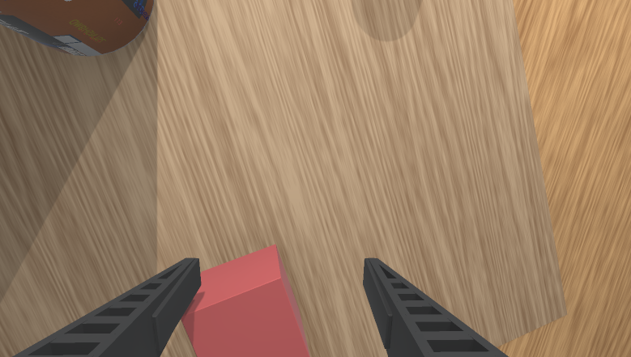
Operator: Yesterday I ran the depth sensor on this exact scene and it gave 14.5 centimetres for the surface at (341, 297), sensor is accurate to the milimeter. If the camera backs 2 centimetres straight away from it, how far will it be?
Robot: It works out to 16.5 centimetres.
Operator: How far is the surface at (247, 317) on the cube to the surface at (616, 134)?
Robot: It comes to 22.9 centimetres.
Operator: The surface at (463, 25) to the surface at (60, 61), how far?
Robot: It comes to 18.4 centimetres.
